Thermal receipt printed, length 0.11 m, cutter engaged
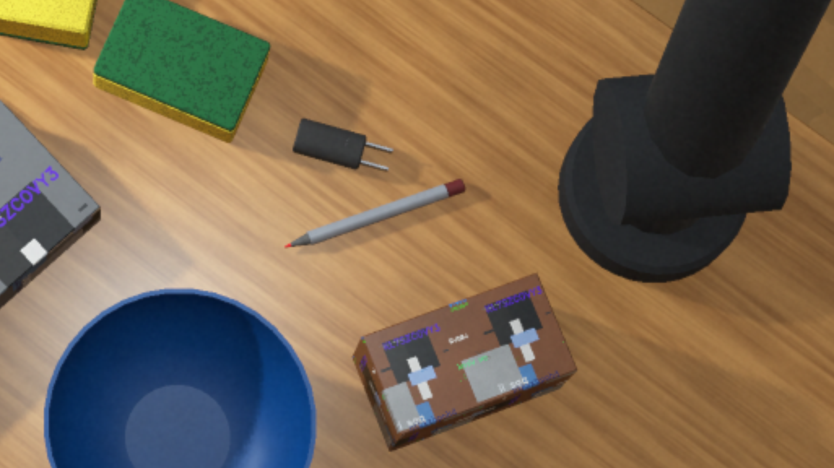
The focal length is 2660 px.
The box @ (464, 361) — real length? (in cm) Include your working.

Distance from the camera ≈ 163.2 cm
Opposite edges: (368, 397), (559, 326)
Apparent size = sqrt((559 - 368)^2 + (397 - 326)^2) = 204 px
True size = distance from the camera * apparent size / focal length = 163.2 * 204 / 2660 = 12.5 cm
